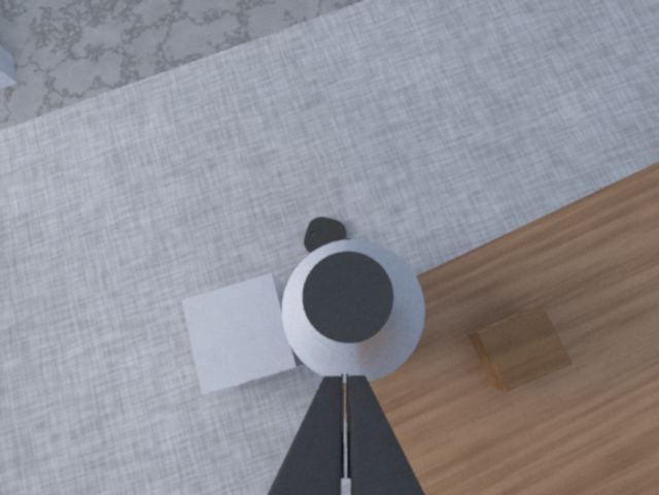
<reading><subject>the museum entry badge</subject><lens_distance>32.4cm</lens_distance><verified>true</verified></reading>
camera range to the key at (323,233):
31cm
